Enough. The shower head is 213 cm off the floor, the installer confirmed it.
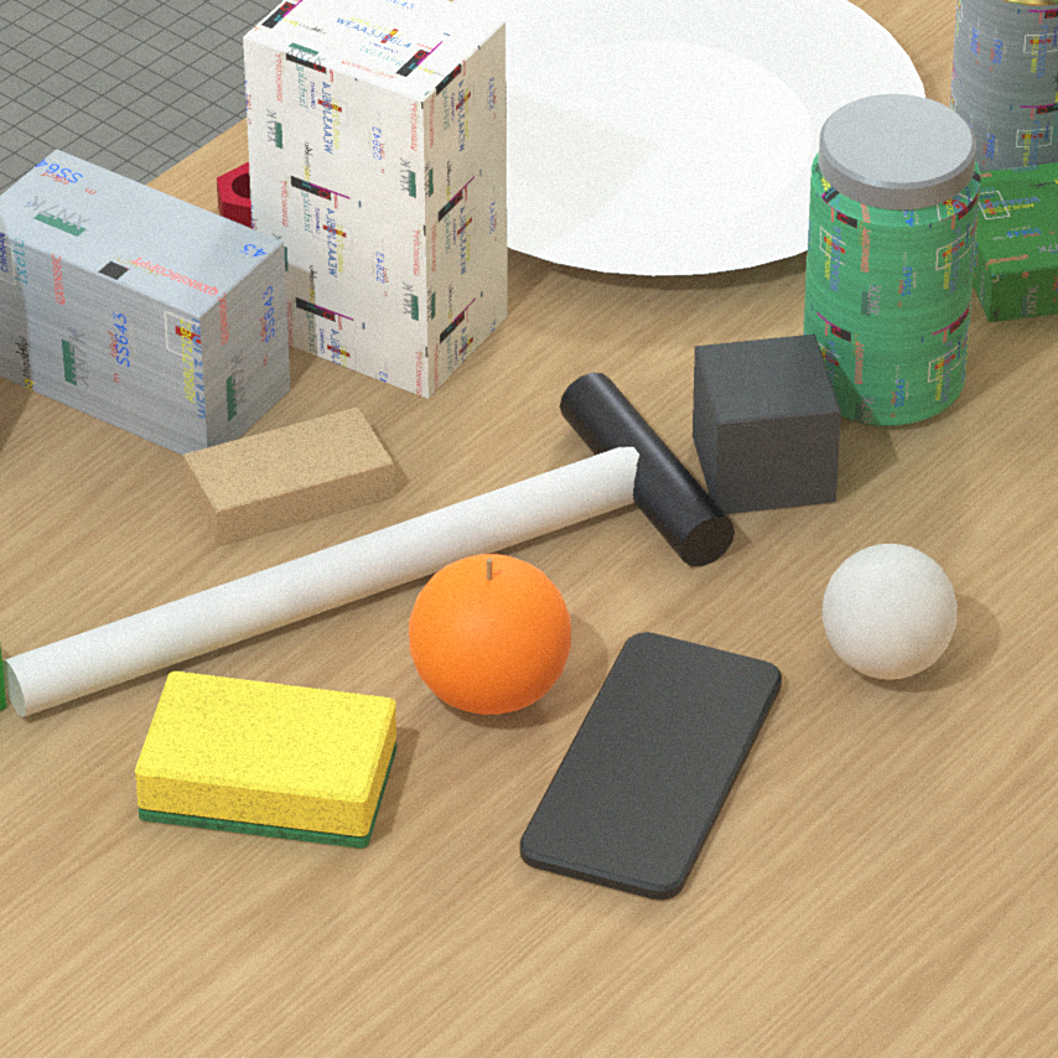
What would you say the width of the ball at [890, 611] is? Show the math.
Distance from the camera ≈ 200.8 cm
Endpoints: (823, 611), (957, 611)
Size in pixels = 957 - 823 = 134 px
Focal length ≈ 4820 px
Physical size = distance from the camera · size in pixels / focal length = 200.8 · 134 / 4820 = 5.6 cm
